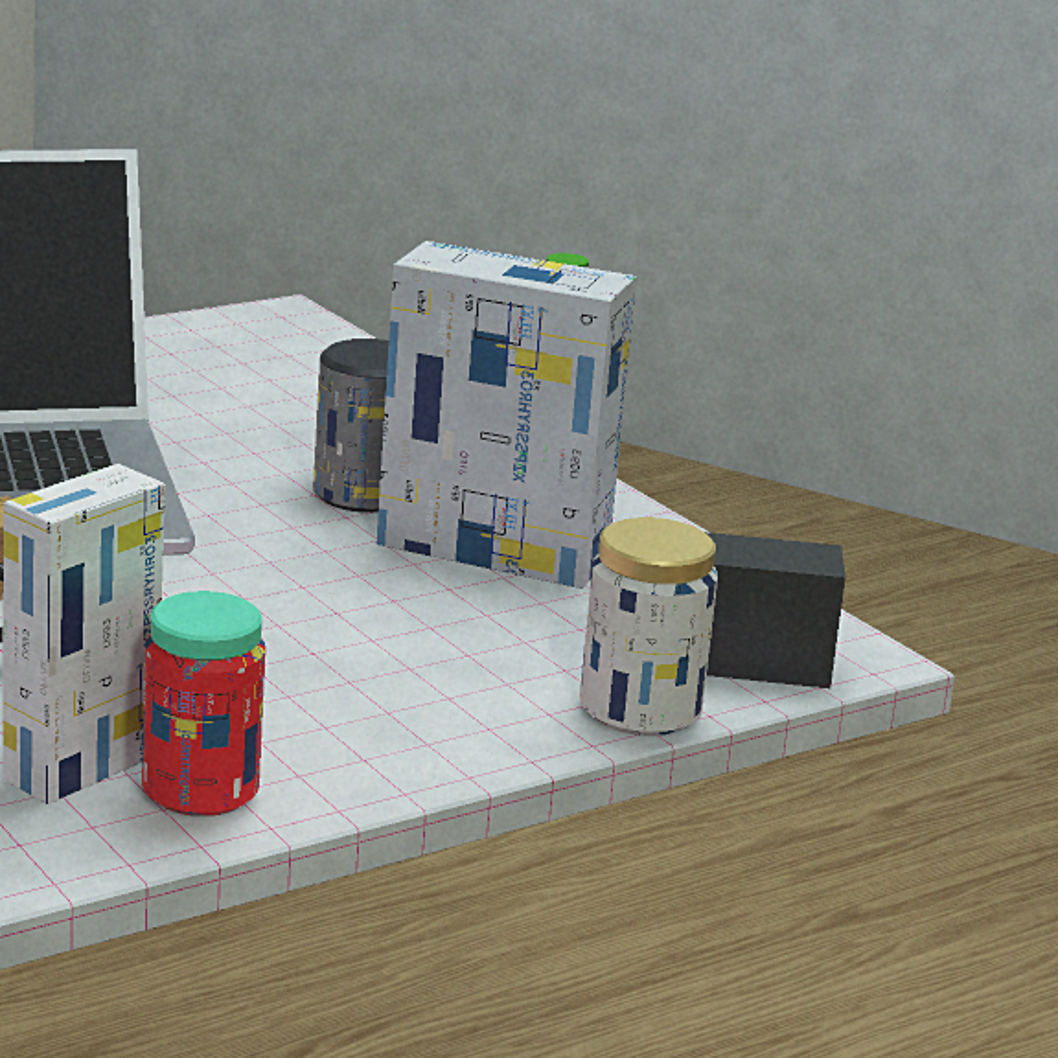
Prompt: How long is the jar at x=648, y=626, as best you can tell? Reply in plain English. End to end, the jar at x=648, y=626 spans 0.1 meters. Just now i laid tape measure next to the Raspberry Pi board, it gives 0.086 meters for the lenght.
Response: The true length of the jar at x=648, y=626, not its pixel size, is 0.1 meters.

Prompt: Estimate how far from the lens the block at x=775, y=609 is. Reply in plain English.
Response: The distance between the lens and the block at x=775, y=609 is 1.25 meters.

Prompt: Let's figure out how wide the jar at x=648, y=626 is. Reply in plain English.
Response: The width across the jar at x=648, y=626 works out to 0.06 meters.

